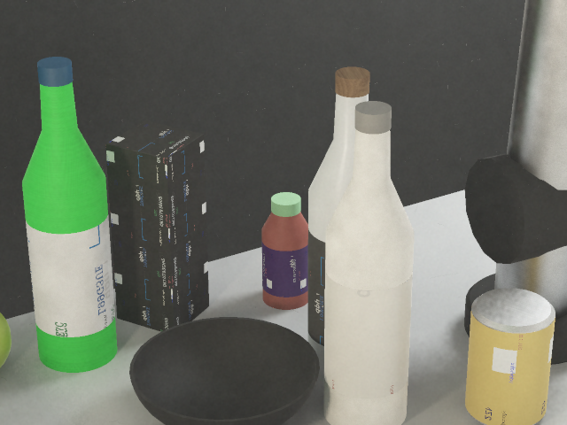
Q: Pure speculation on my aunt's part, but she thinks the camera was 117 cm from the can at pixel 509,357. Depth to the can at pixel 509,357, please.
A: 121 cm
